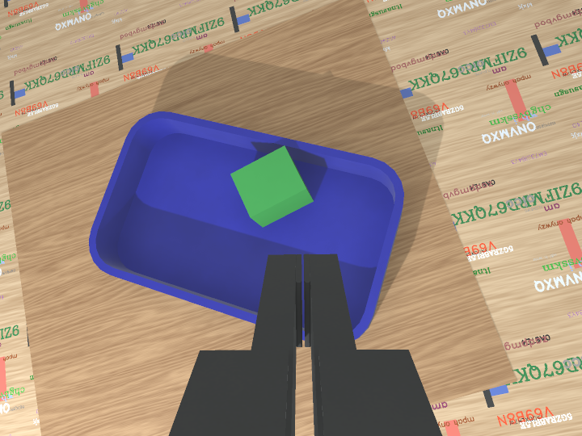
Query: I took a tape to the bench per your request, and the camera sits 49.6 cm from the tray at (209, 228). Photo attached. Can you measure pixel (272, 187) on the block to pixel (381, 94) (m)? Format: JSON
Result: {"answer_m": 0.162}
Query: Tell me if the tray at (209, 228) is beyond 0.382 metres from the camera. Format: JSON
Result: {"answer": true}
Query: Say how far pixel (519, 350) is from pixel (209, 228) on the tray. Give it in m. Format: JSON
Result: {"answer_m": 0.32}
